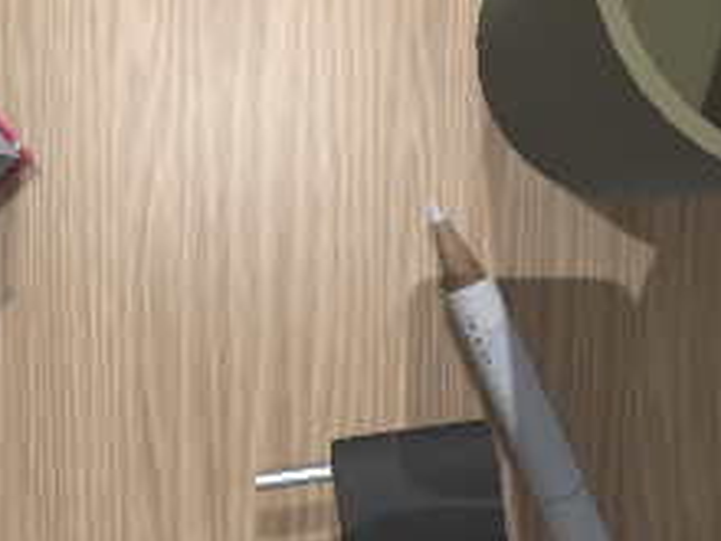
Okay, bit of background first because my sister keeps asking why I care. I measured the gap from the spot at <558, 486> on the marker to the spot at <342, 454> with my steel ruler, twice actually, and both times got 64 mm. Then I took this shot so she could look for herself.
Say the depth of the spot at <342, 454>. ~294 mm.
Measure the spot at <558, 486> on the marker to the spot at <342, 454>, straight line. 64 mm.
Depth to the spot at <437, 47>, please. ~311 mm.
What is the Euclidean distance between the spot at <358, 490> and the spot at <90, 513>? ~87 mm.
